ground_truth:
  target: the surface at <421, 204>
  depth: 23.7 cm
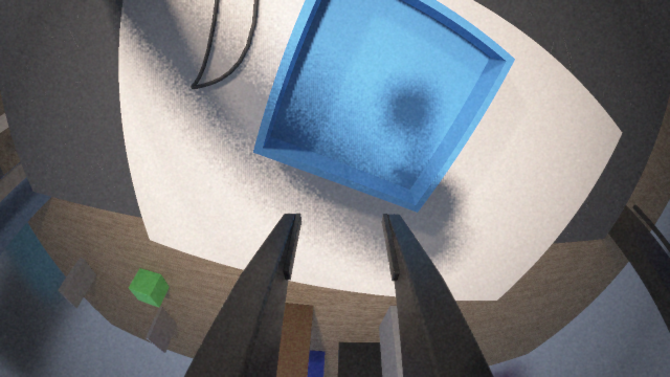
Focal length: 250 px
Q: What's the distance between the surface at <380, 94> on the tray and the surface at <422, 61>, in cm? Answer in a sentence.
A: I get 4.9 cm.
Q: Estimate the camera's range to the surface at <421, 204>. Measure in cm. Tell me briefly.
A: 23.7 cm from the camera.
